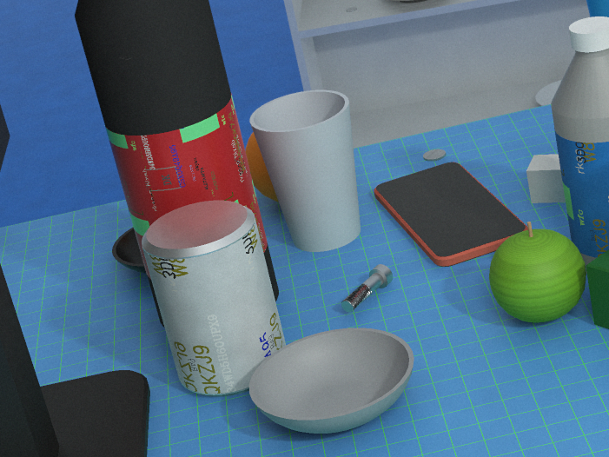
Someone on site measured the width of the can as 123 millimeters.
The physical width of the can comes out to 123 millimeters.
